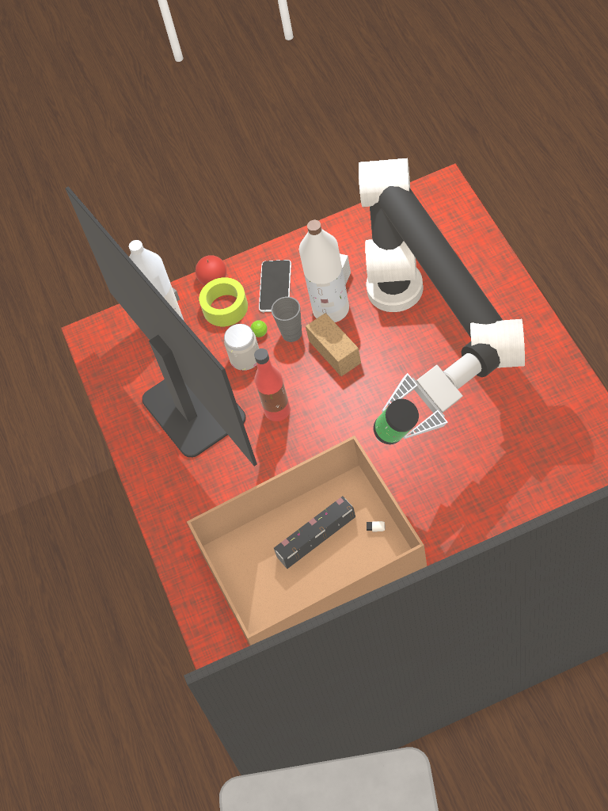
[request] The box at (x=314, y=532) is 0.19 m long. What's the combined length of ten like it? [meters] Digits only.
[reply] 1.9
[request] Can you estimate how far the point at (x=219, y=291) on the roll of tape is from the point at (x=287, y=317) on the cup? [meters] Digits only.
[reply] 0.19
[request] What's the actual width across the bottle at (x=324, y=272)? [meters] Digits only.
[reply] 0.08
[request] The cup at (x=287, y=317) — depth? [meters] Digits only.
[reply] 3.12
